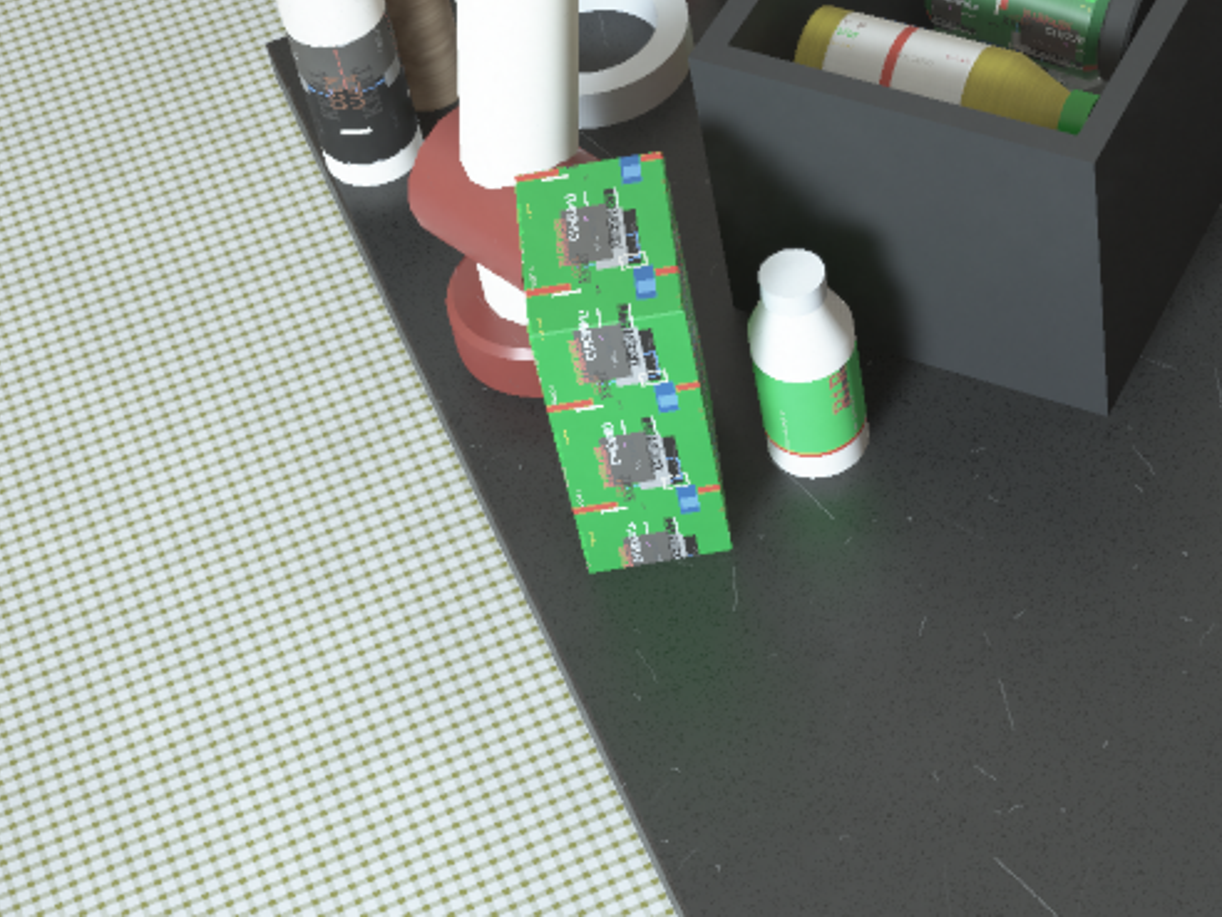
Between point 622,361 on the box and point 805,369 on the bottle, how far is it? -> The distance is about 0.11 metres.
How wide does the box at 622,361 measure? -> Maybe 0.07 metres.
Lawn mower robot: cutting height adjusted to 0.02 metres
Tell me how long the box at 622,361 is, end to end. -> Maybe 0.19 metres.
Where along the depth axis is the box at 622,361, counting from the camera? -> Roughly 1.36 metres.
